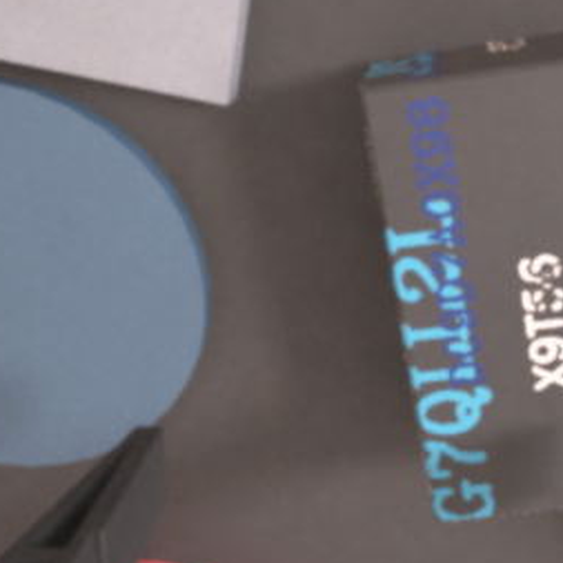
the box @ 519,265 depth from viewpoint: 13 centimeters
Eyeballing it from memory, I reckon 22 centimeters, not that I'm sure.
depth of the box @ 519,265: 13 centimeters
